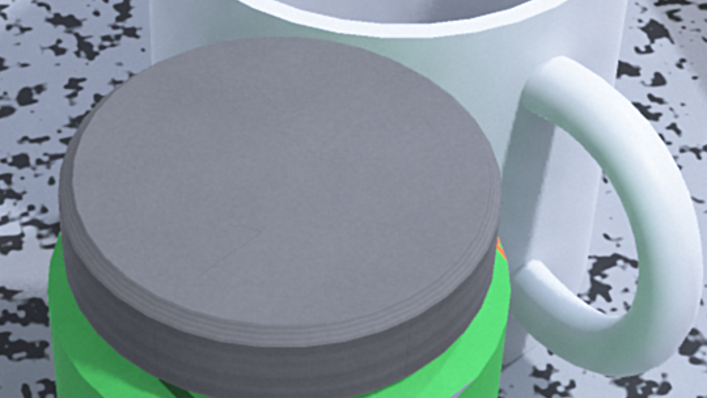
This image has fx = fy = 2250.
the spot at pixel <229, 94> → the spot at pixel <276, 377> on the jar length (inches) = 1.8
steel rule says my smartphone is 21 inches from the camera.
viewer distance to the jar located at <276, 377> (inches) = 11
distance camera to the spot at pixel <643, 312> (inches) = 13.7
